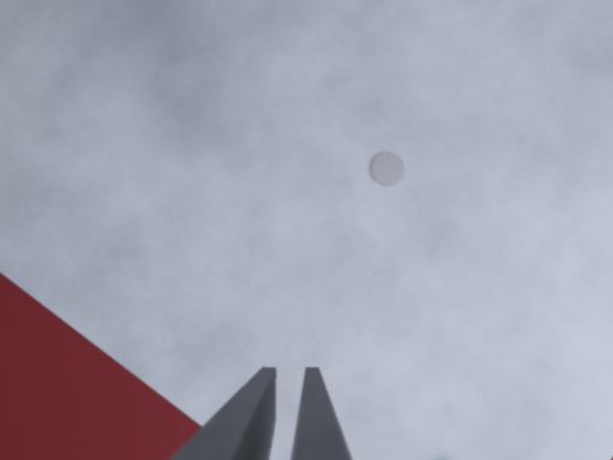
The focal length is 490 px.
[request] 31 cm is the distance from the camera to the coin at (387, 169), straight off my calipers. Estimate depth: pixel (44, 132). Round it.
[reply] roughly 31 cm
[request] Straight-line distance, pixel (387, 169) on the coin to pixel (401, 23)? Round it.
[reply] roughly 9 cm
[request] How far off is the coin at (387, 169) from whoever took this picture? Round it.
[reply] 31 cm
